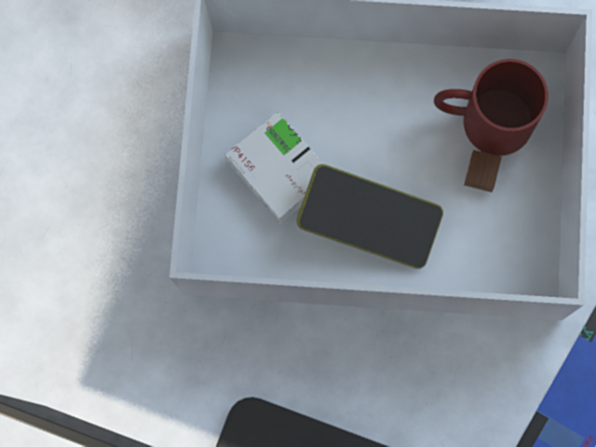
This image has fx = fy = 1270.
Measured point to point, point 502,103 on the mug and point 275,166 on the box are 0.26m apart.
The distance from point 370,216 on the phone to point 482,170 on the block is 0.13m.
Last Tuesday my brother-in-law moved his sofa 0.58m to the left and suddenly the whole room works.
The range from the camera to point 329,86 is 1.39m.
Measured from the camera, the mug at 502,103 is 1.37m away.
